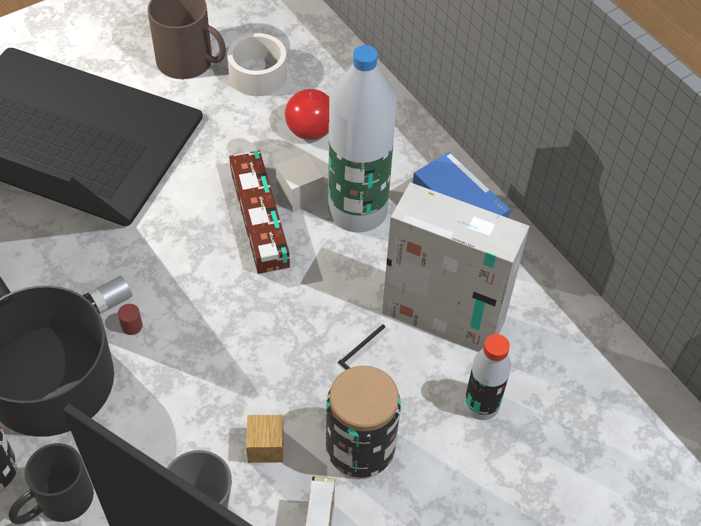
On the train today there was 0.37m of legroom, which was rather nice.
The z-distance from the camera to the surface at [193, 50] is 1.71m.
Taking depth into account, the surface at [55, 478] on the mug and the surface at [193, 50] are 0.71m apart.
